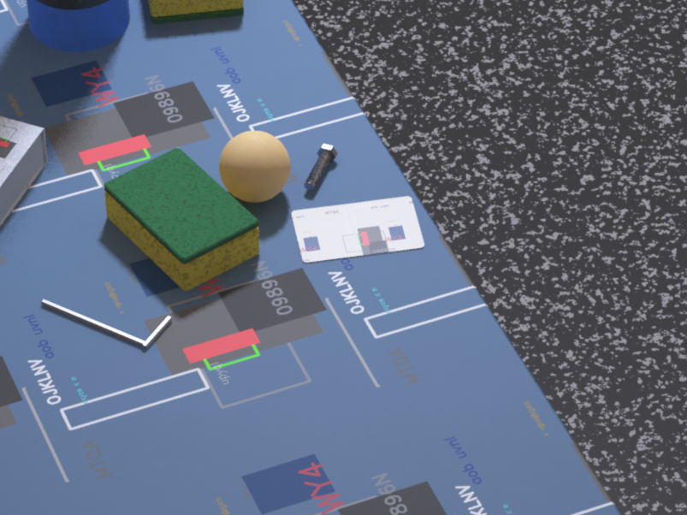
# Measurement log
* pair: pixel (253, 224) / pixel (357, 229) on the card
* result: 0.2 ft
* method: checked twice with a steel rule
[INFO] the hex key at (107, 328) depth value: 5.3 ft
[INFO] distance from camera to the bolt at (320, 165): 5.6 ft
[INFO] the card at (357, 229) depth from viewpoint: 5.5 ft
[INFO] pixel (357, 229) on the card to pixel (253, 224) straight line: 0.2 ft
